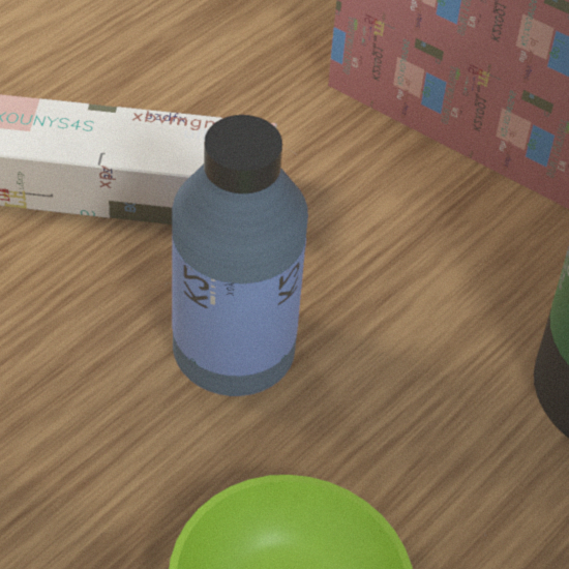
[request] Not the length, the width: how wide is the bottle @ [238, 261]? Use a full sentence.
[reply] The bottle @ [238, 261] has a width of 5.3 cm.
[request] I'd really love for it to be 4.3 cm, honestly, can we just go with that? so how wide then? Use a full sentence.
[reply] The bottle @ [238, 261] has a width of 5.3 cm.
